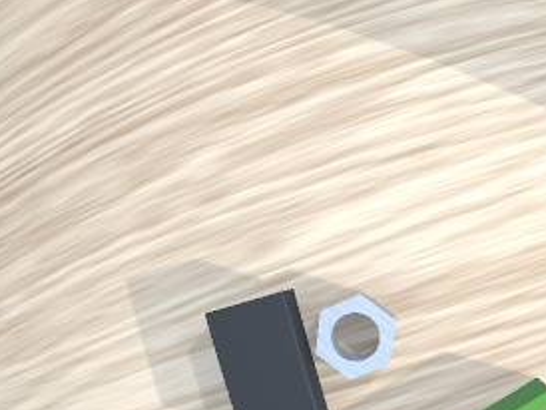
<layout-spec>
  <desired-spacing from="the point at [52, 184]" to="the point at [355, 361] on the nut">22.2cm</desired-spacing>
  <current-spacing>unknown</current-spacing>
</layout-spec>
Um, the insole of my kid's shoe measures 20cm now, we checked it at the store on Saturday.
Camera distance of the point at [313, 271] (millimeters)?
~238 mm.
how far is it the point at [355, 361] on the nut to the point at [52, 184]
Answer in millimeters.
~185 mm.
